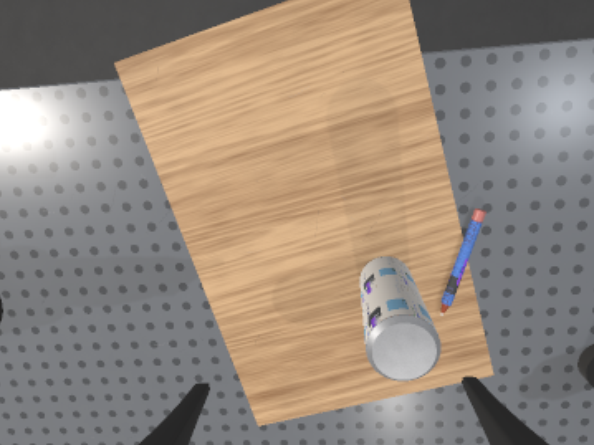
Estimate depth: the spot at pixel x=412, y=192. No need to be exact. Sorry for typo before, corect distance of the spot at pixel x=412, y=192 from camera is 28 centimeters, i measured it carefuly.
28 centimeters
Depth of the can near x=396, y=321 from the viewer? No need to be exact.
20 centimeters
